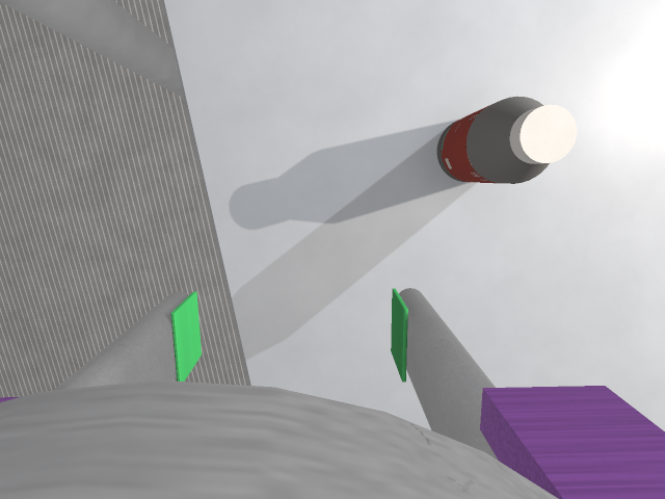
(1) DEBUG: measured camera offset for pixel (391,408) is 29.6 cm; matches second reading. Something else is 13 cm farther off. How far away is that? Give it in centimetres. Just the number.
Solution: 42.6
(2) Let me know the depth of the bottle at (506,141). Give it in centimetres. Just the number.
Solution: 17.9
